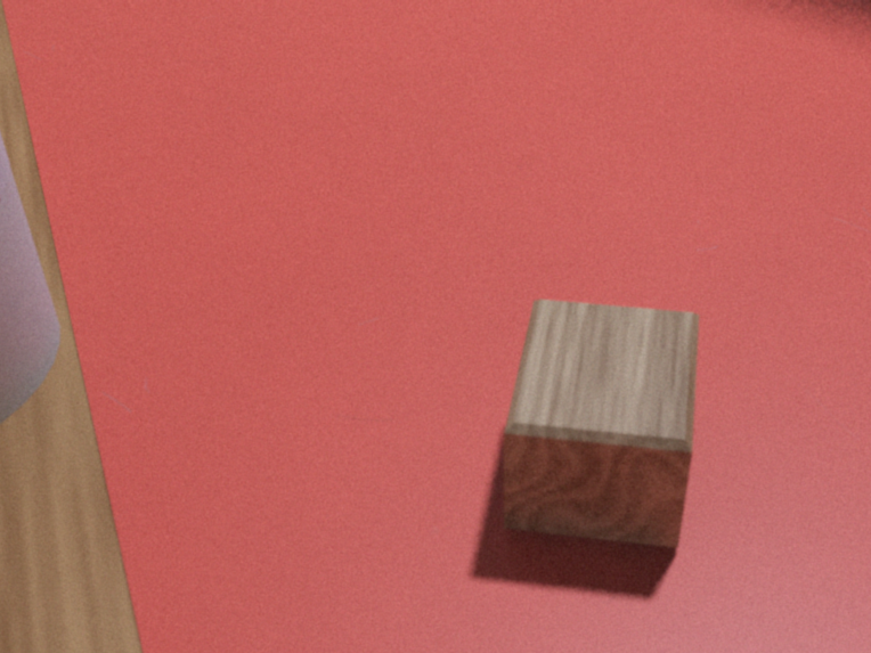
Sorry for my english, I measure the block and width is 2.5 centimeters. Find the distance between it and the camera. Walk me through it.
True span ≈ 2.5 cm, as given
Edge pixels: (509, 410), (692, 430)
Span in the image = √((692 - 509)² + (430 - 410)²) = 184 px
Focal length ≈ 1190 px
Distance = focal length × true span / span in the image = 1190 × 2.5 / 184 = 16.2 cm
